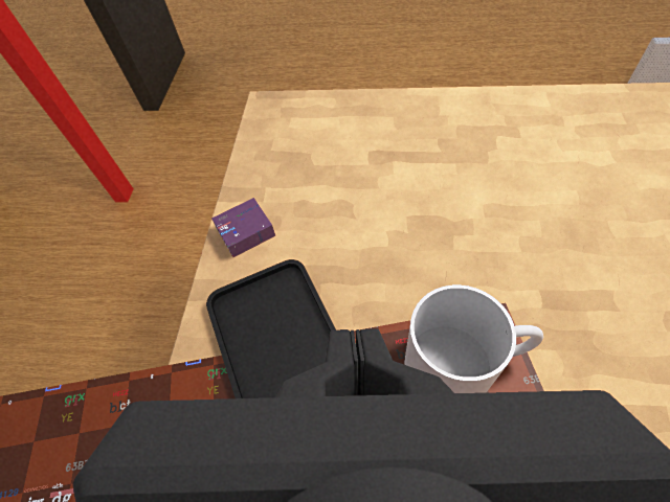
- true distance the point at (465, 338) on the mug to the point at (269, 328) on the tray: 21.6 centimetres
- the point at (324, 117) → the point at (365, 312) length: 35.1 centimetres
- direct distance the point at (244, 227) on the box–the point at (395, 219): 19.6 centimetres
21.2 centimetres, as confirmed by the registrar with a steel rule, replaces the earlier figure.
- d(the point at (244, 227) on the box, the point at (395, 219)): 21.2 centimetres
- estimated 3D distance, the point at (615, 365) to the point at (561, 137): 36.9 centimetres
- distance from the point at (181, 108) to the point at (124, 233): 83.9 centimetres
